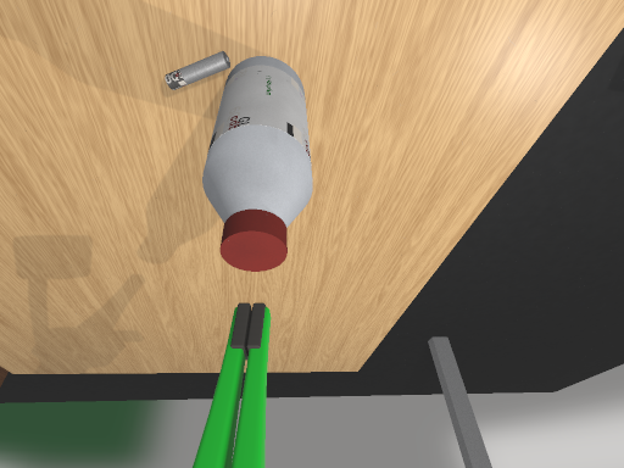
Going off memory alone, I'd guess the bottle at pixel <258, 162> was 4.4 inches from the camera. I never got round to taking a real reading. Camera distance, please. Looks like 6 inches.
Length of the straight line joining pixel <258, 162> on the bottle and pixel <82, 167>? approx 8.4 inches
